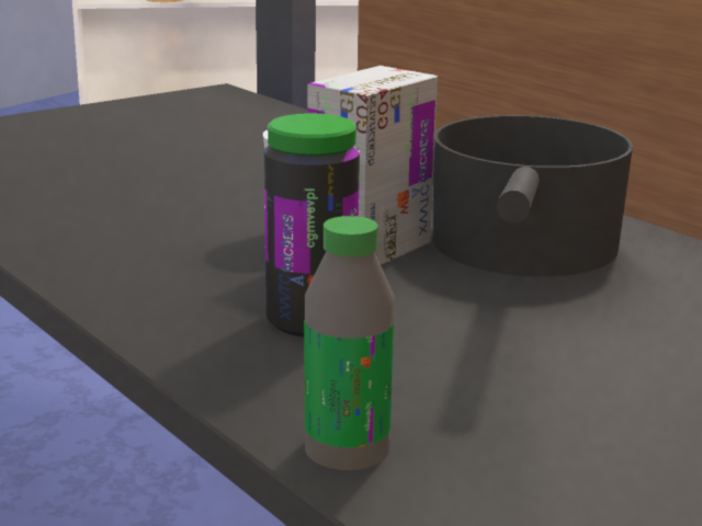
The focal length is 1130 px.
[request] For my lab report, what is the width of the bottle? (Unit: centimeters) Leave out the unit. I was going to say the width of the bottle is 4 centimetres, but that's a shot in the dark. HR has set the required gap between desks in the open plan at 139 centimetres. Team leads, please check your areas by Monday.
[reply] 5
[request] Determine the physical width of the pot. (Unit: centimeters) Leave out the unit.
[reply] 16.1
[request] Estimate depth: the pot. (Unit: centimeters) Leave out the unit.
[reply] 91
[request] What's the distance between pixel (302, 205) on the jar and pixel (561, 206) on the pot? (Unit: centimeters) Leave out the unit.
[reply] 24.4
